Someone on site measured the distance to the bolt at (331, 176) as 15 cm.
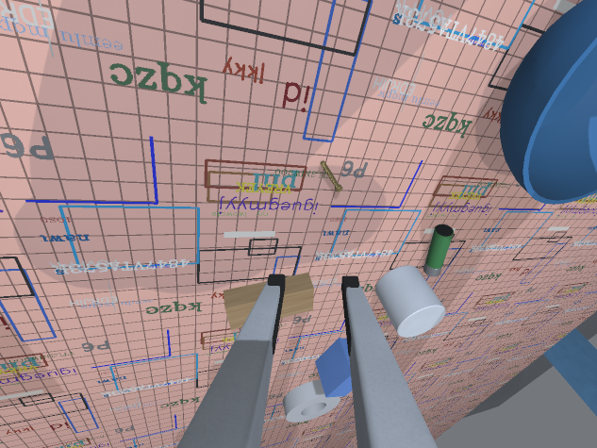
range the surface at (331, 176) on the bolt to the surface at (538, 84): 8.8 cm
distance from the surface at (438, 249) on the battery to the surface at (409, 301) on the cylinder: 3.9 cm
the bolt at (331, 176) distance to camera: 15 cm
